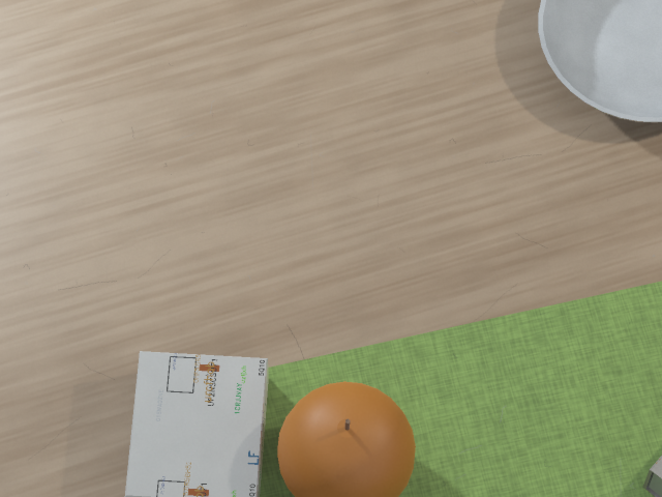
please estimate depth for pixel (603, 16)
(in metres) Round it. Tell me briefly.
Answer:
Maybe 1.4 metres.
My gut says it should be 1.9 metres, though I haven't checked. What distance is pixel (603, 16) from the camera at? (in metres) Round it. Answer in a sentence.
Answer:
Pixel (603, 16) sits about 1.4 metres away.
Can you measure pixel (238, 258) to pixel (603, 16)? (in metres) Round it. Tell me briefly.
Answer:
About 0.3 metres apart.
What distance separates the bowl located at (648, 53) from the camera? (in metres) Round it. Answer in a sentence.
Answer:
It's roughly 1.4 metres from the lens.
